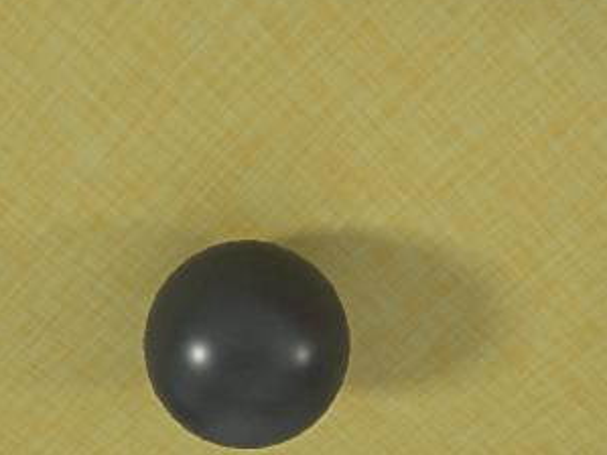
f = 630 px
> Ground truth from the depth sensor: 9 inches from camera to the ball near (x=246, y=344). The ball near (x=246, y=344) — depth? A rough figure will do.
The depth is 9 inches.
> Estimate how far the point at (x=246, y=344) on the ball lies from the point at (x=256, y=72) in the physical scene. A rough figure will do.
Straight line: 5 inches.
